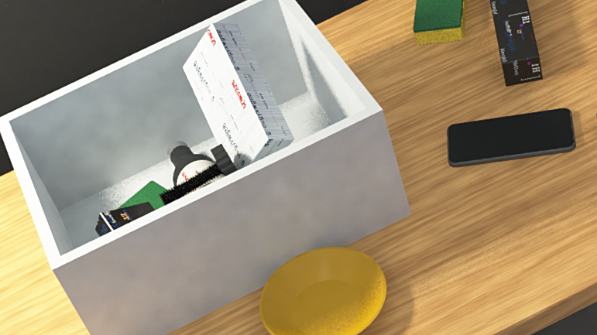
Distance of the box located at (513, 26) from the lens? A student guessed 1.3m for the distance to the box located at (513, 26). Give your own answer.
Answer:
1.63m
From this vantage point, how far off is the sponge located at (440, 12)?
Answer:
1.71m
